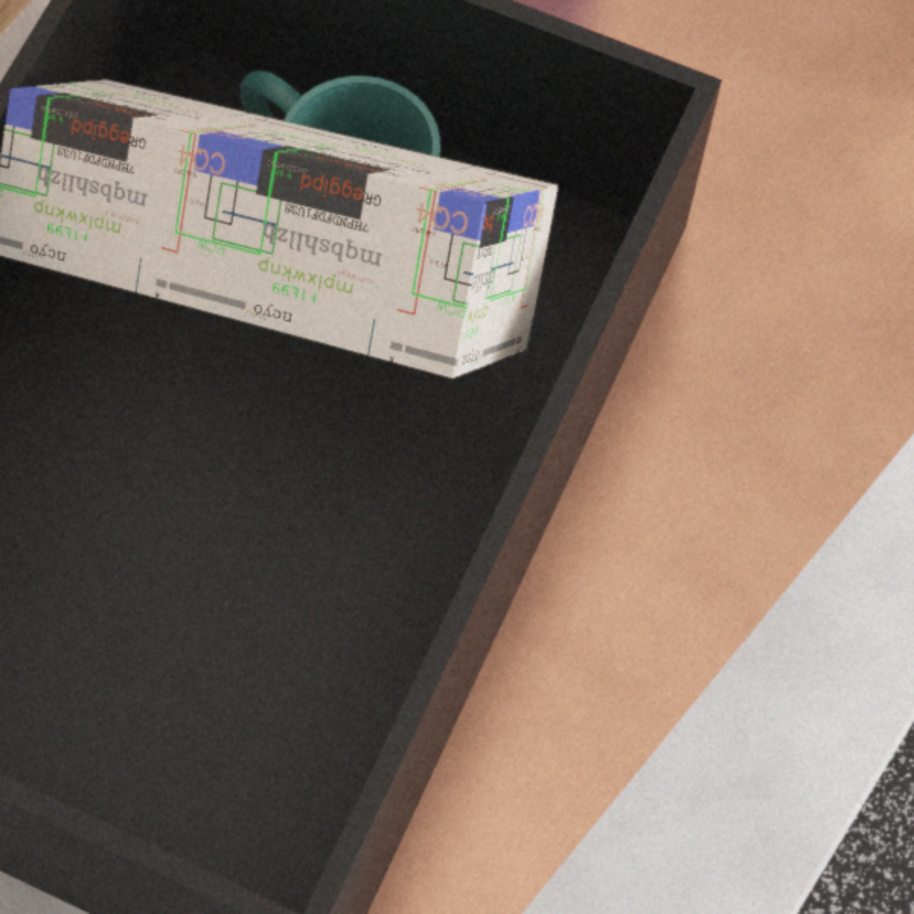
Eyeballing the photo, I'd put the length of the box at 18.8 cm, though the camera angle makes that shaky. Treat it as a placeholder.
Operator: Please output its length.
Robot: About 21.8 cm
